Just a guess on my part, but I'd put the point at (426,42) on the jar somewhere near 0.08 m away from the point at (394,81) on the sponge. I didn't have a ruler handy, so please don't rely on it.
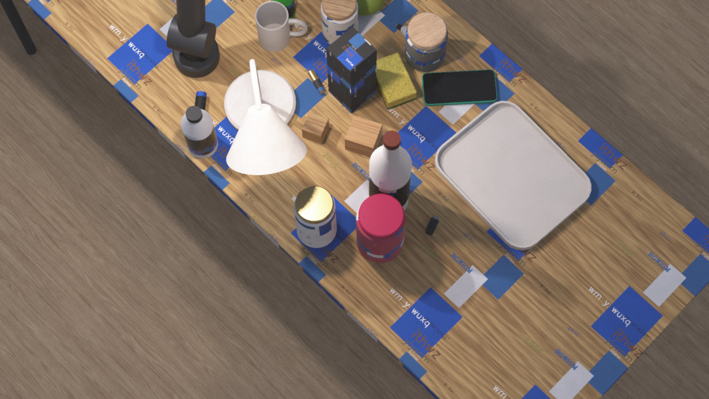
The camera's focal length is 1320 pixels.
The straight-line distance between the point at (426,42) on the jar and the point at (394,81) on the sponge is 0.11 m.
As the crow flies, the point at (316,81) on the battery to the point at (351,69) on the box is 0.2 m.
